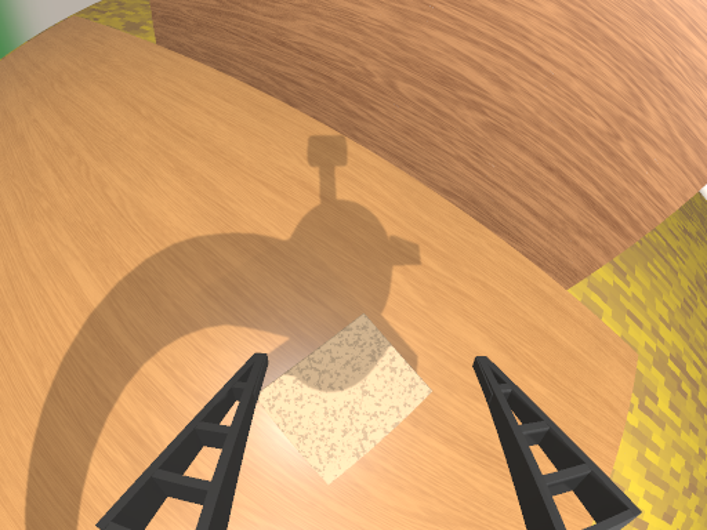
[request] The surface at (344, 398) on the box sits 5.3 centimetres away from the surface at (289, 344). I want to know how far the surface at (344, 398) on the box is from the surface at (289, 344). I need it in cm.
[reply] 5.3 centimetres
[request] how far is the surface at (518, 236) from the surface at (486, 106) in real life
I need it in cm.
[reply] 21.7 centimetres
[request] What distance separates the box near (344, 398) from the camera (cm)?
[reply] 15.6 centimetres.
